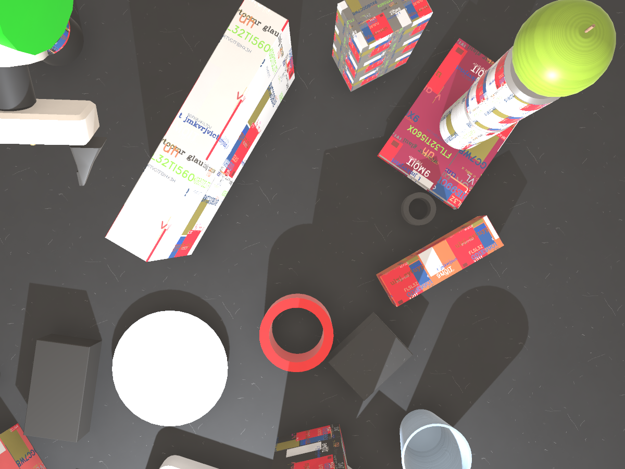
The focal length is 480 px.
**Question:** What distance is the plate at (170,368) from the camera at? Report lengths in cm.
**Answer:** 70.6

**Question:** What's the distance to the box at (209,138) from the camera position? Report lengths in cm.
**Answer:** 51.8

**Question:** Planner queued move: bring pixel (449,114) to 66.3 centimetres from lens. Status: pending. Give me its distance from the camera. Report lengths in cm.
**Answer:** 63.8

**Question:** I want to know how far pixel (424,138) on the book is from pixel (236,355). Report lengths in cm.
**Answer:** 42.2

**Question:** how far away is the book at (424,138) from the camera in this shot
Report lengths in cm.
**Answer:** 68.9

